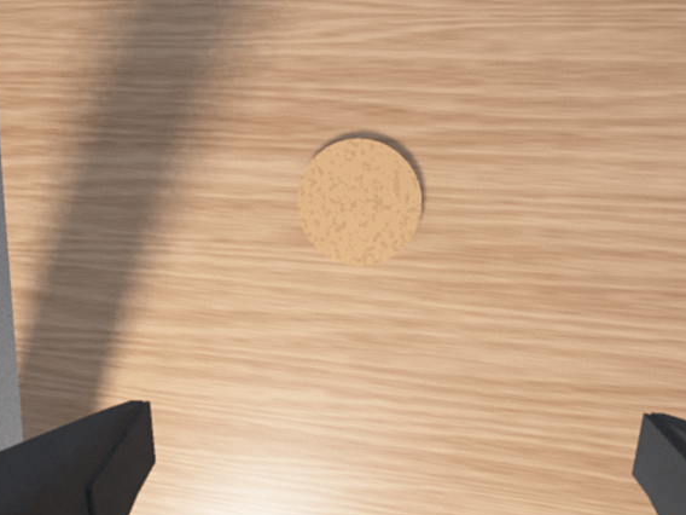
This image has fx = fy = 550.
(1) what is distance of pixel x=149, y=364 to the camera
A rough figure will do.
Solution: The depth is 18 inches.
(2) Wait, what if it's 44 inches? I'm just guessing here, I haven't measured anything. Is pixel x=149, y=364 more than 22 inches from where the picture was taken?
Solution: No.
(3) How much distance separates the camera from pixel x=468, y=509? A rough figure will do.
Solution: I'd estimate 16 inches.
